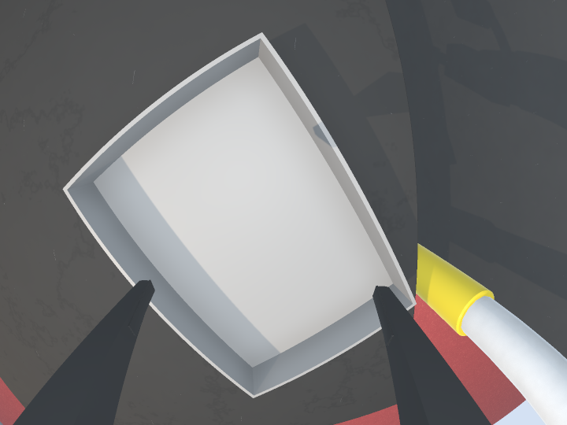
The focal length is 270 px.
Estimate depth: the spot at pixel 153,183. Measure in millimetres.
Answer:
256mm.
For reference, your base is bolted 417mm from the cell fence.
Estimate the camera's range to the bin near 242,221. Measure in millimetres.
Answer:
Maybe 277mm.
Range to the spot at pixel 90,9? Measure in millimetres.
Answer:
Maybe 195mm.
